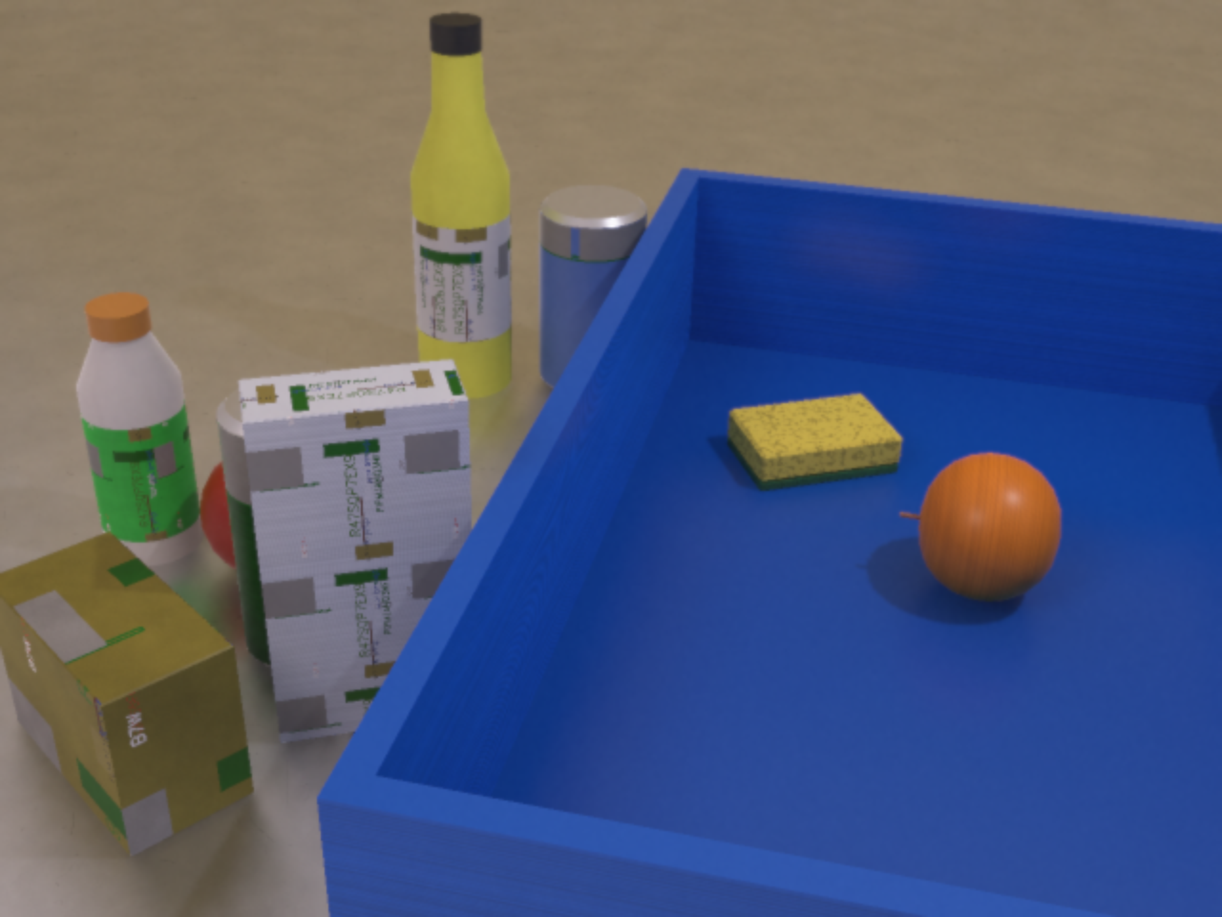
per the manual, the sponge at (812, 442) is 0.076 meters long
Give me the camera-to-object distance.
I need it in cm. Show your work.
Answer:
Actual size: about 7.6 cm (as stated)
Edges: (733, 452), (895, 431)
Size in pixels = sqrt((895 - 733)^2 + (452 - 431)^2) = 163 px
Focal length: about 1460 px
Depth = focal length * actual size / size in pixels = 1460 * 7.6 / 163 = 68.1 cm
